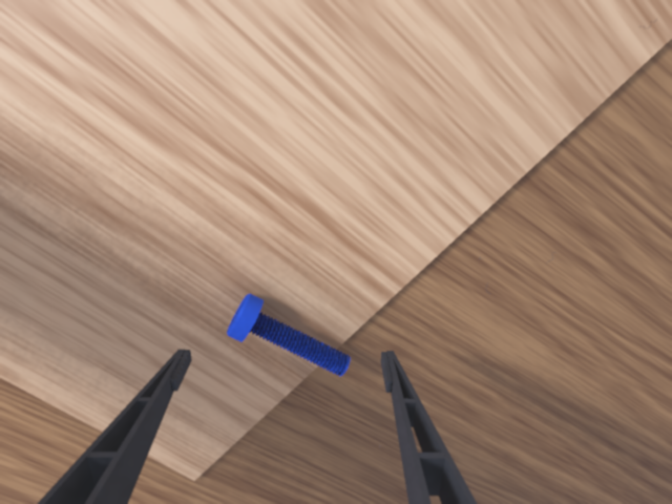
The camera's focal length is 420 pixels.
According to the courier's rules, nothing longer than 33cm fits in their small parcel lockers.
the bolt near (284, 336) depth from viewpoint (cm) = 17.2
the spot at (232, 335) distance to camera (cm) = 16.6
